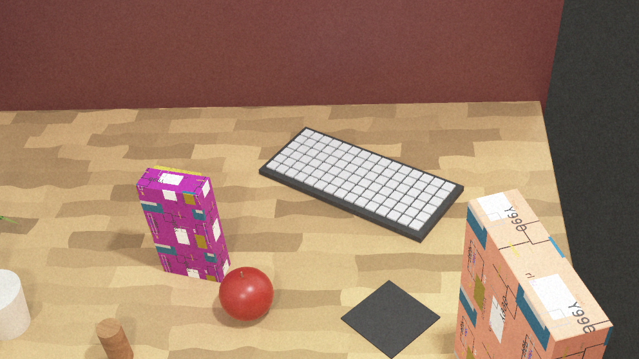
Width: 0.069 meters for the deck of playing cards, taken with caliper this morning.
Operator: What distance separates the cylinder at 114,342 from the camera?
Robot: Maybe 0.945 meters.
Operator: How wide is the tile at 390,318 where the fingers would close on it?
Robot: Roughly 0.09 meters.
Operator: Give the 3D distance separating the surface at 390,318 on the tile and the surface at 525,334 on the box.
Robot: Roughly 0.312 meters in a straight line.
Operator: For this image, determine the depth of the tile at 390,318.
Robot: 0.989 meters, roughly.
